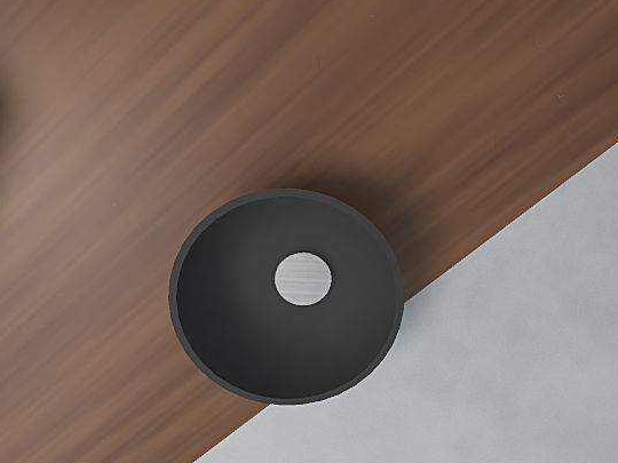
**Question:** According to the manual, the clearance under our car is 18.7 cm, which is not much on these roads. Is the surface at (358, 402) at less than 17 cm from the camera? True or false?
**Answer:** false

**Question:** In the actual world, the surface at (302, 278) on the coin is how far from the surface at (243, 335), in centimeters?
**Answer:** about 3.6 cm

